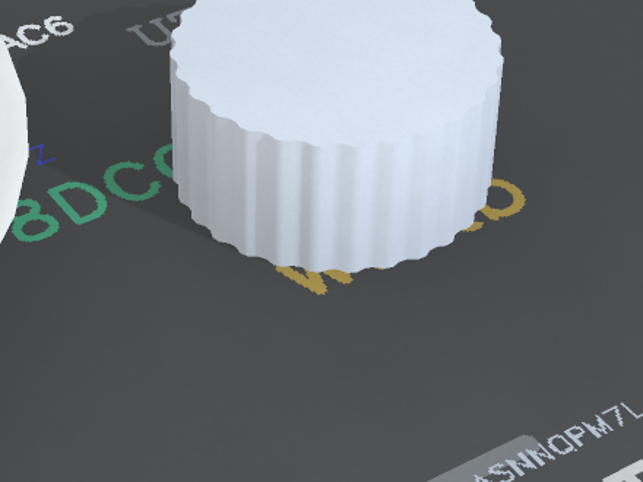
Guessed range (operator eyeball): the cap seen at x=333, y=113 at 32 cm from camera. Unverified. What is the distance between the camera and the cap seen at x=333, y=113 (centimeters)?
34.5 cm
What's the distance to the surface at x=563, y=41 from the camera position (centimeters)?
41.2 cm
